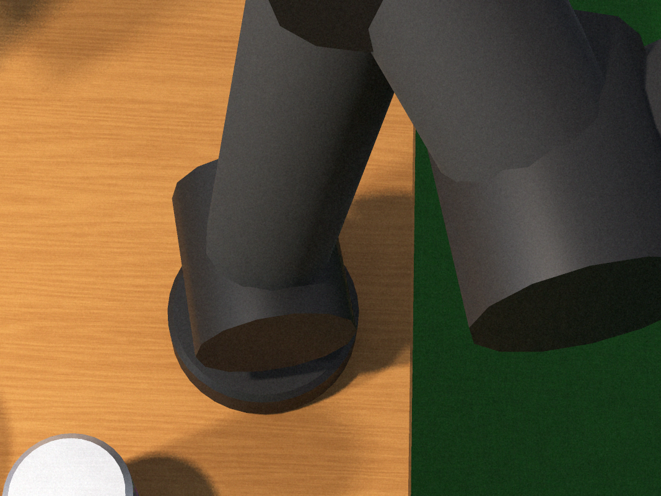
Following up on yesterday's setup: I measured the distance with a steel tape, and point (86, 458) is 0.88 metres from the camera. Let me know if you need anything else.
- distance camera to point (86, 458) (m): 0.88
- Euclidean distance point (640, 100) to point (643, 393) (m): 1.55
